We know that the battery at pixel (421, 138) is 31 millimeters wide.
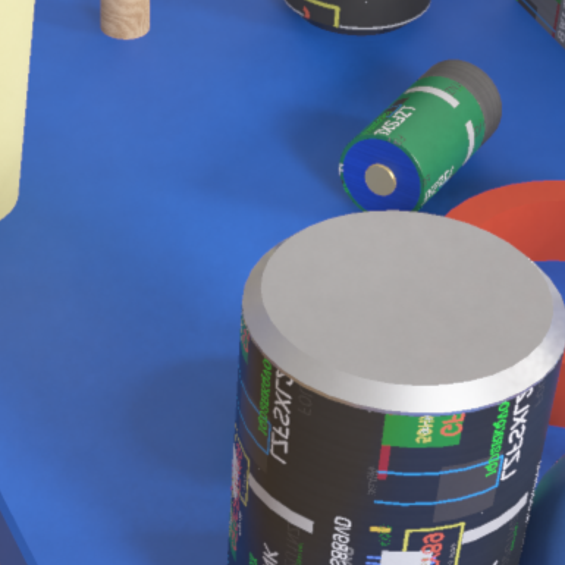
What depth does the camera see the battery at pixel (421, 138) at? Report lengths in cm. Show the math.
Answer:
Physical span = 3.1 cm (given)
Edge pixels: (390, 106), (453, 174)
Apparent span = √((453 - 390)² + (174 - 106)²) = 93 px
Focal length ≈ 1790 px
Distance = focal length × physical span / apparent span = 1790 × 3.1 / 93 = 59.7 cm
